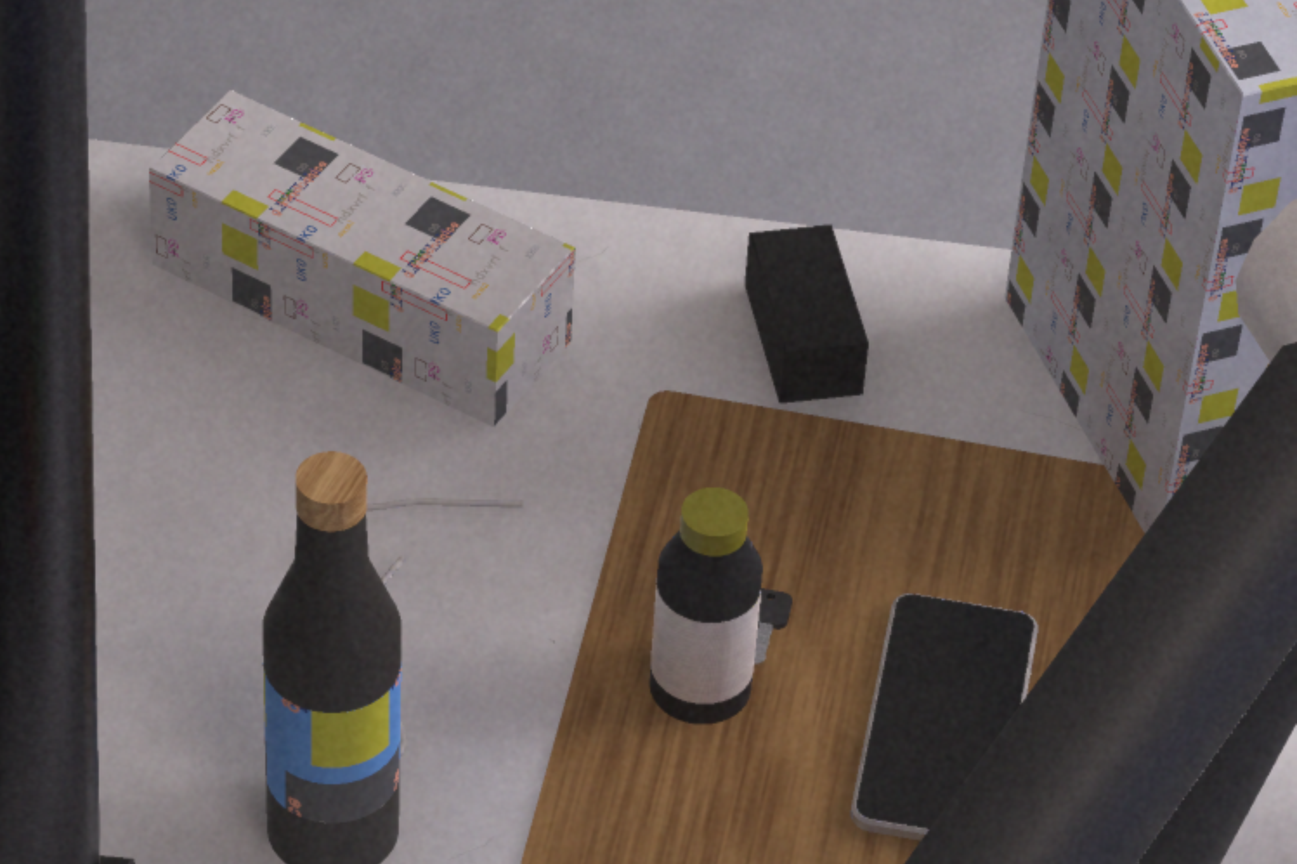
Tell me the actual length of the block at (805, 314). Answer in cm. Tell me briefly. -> Maybe 9 centimeters.
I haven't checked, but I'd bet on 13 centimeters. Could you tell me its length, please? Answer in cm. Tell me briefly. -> Probably 9 centimeters.
